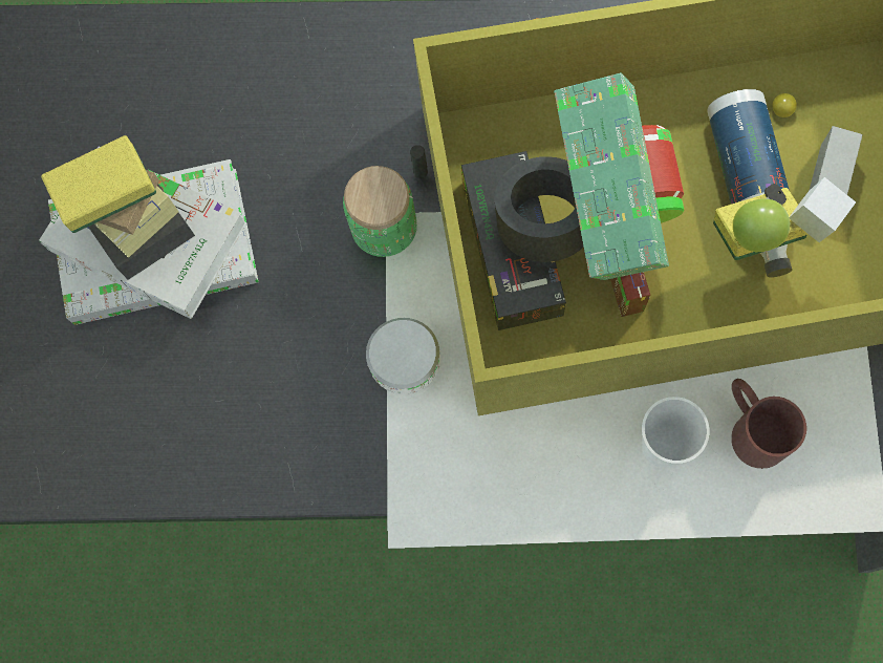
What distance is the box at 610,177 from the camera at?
4 feet.
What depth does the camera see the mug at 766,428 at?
4 feet.
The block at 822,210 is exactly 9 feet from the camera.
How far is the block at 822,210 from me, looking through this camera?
9 feet.
